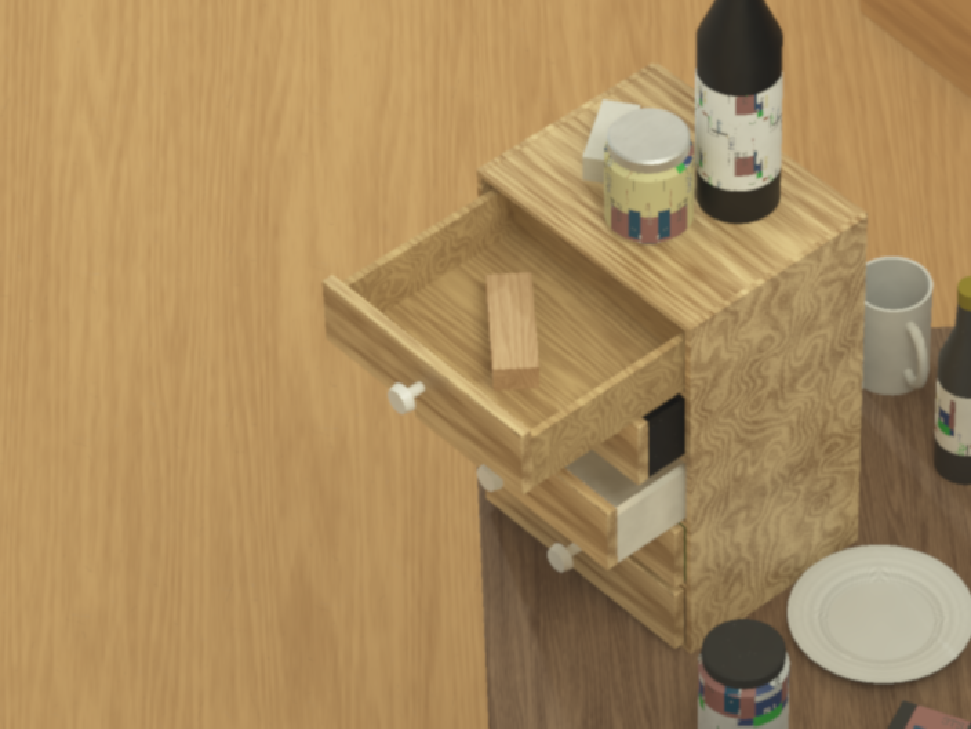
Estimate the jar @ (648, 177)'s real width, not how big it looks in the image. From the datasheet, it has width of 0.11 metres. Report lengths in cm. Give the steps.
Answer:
Actual span = 11.0 cm (from the question)
So the width is 11.0 cm.
